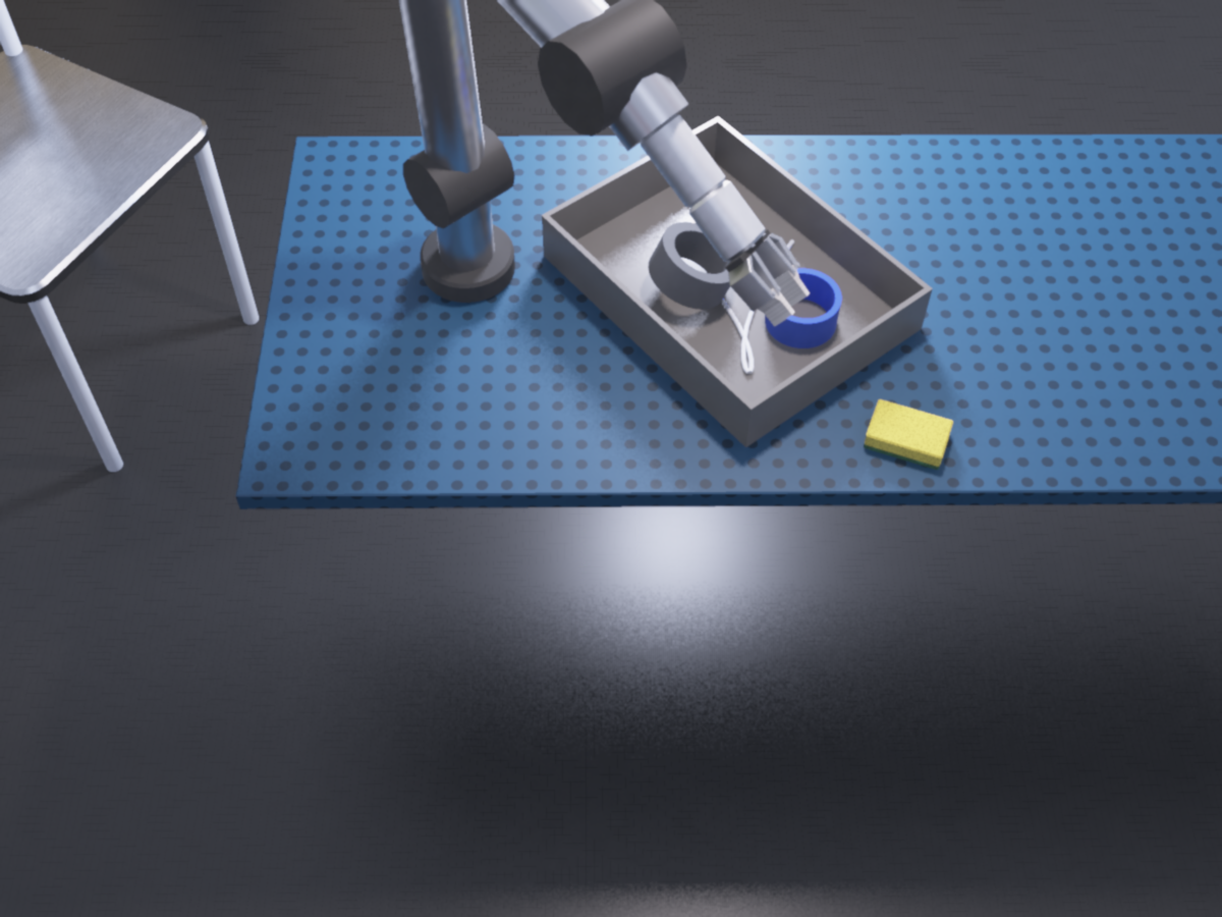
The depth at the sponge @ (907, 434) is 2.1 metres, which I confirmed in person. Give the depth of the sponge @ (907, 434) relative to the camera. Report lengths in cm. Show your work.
Depth = 210.0 cm, as given
No estimate is needed, so the answer is 210.0 cm.
